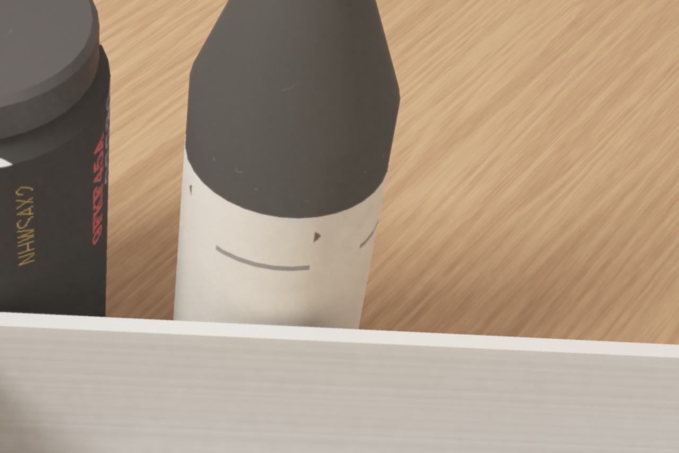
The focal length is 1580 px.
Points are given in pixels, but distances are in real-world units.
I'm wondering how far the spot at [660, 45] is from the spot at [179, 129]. 23 cm
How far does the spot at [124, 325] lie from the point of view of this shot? 45.8 cm
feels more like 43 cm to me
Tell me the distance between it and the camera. 45.8 cm
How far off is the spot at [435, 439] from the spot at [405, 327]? 8.2 cm
